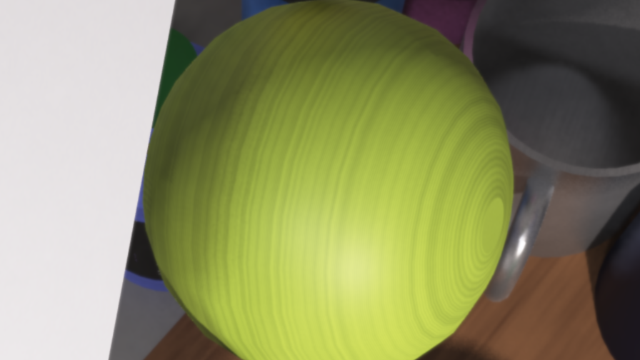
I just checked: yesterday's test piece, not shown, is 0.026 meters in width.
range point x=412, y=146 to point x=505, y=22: 0.3 meters
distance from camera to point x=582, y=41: 0.56 meters
